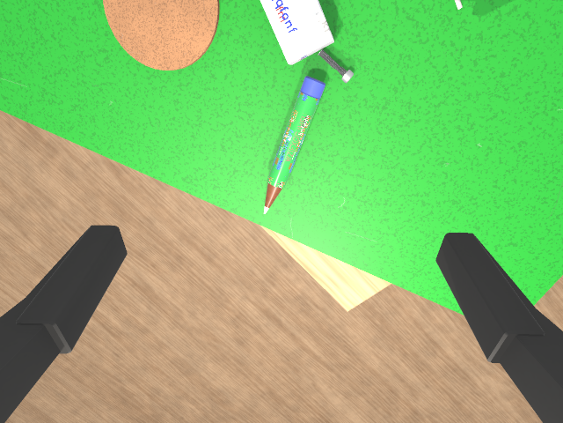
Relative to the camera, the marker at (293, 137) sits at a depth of 28 cm.
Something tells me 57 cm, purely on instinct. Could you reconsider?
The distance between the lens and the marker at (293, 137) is 28 cm.
